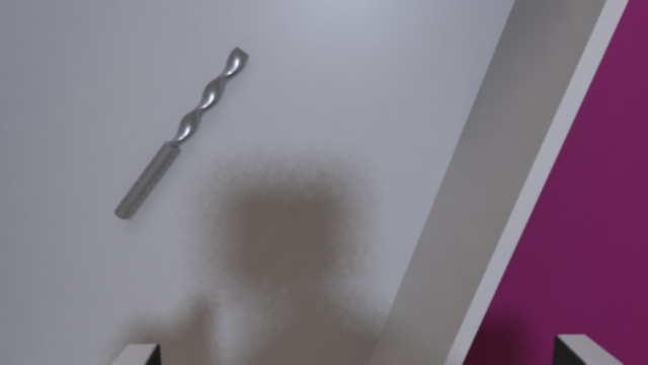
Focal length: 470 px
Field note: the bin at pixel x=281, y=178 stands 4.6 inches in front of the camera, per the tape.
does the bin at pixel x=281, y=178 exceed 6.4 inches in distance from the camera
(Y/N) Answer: N.
